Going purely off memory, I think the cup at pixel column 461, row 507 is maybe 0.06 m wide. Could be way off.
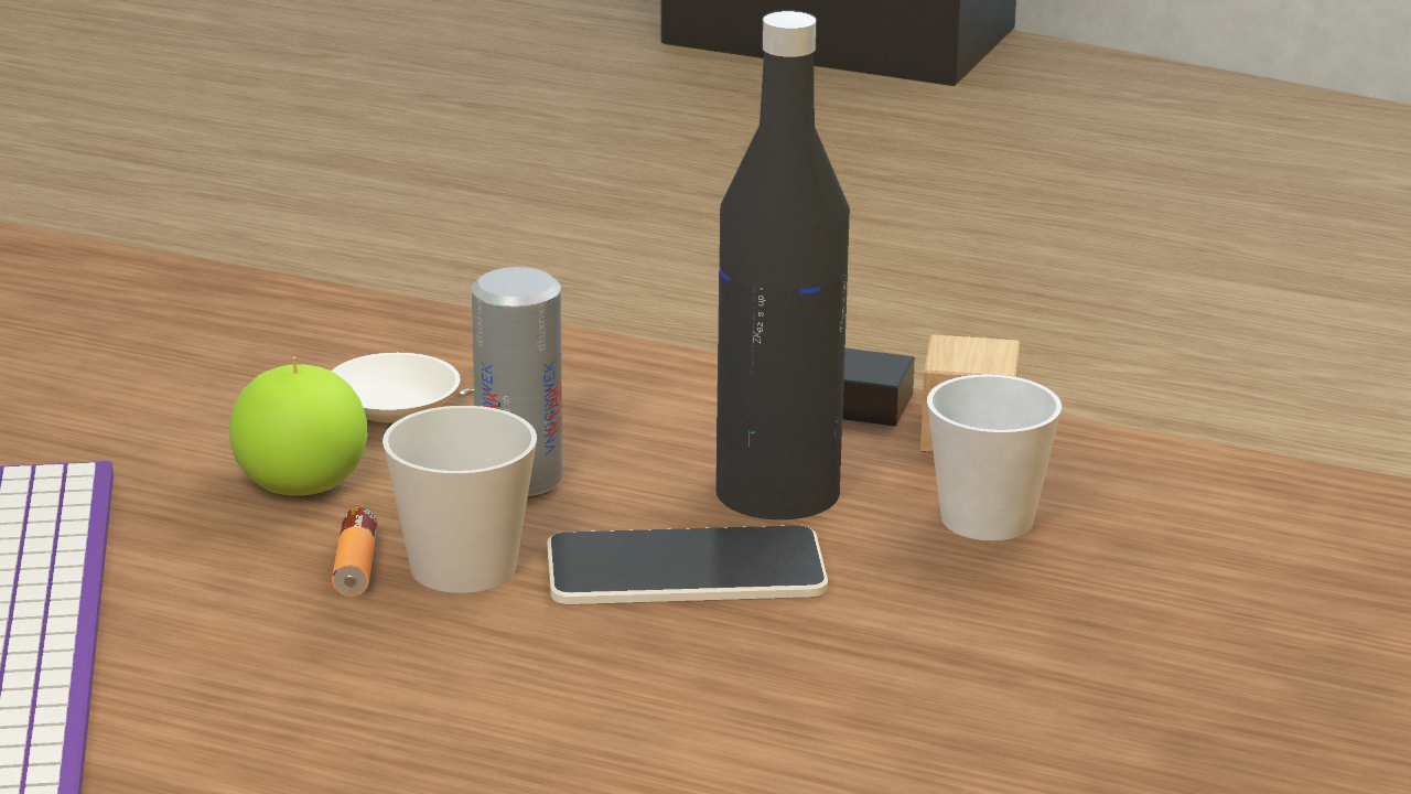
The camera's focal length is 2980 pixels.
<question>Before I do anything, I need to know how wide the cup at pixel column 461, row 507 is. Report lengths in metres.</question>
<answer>0.07</answer>
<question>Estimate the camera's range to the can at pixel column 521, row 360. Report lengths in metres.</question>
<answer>1.77</answer>
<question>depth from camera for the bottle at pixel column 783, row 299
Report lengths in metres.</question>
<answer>1.73</answer>
